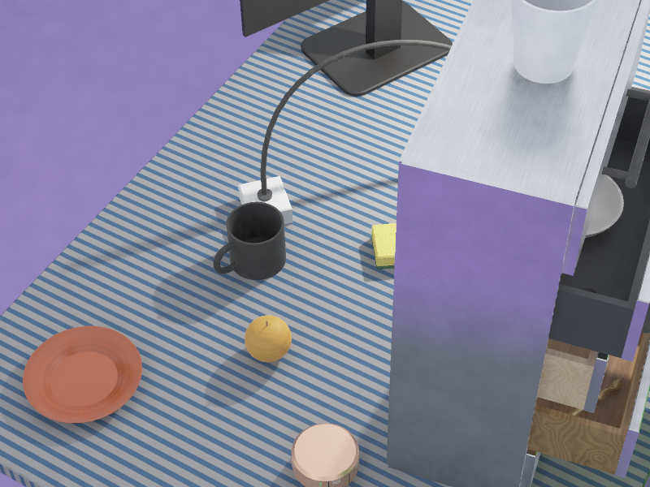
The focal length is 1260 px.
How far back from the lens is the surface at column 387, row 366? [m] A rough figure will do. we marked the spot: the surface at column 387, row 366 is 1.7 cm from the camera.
It looks closer to 1.7 meters, so I'd double-check that 1.7 cm.
